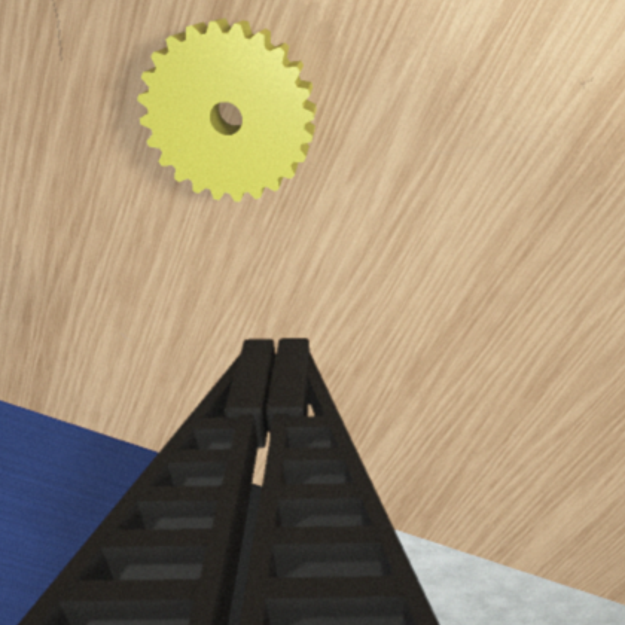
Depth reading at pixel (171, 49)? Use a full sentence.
The camera is separated from pixel (171, 49) by 16 cm.
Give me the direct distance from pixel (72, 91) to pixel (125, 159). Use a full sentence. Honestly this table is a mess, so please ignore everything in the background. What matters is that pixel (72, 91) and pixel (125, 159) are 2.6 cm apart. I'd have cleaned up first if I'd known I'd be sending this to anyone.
The segment joining pixel (72, 91) and pixel (125, 159) has a length of 2.6 cm.
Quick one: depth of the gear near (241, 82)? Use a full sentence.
The depth of the gear near (241, 82) is 16.2 cm.
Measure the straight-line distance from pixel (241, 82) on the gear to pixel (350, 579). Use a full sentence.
The segment joining pixel (241, 82) on the gear and pixel (350, 579) has a length of 14 cm.
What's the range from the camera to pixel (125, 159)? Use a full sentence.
The distance between the lens and pixel (125, 159) is 19.1 cm.
